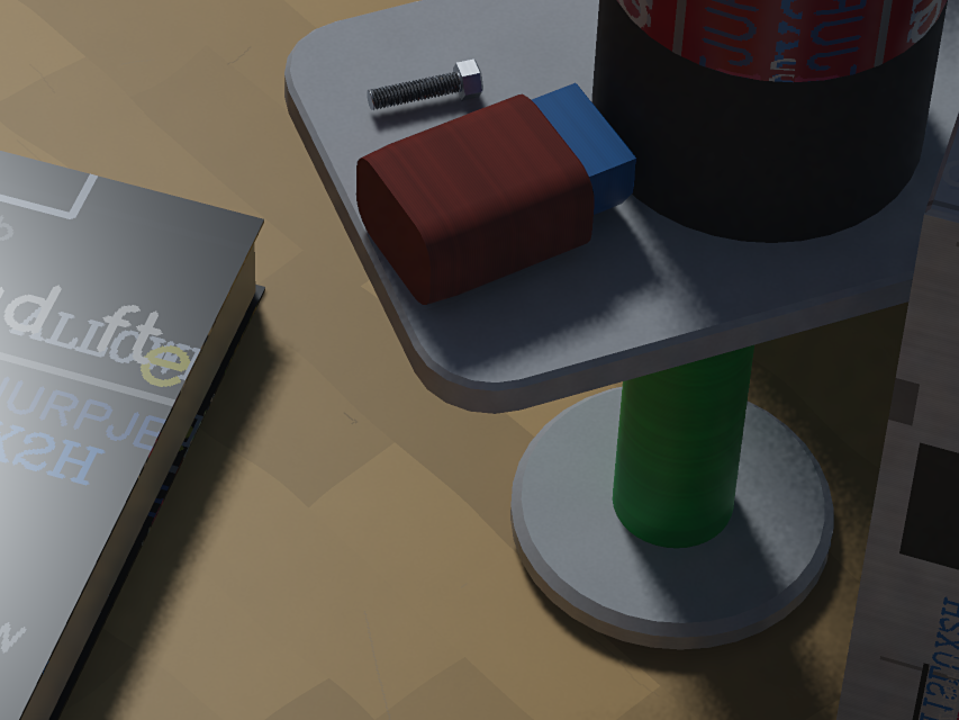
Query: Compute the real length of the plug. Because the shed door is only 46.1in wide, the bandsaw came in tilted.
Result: It's about 1.8in long.
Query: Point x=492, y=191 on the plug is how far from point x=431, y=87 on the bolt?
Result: Around 1.7in.
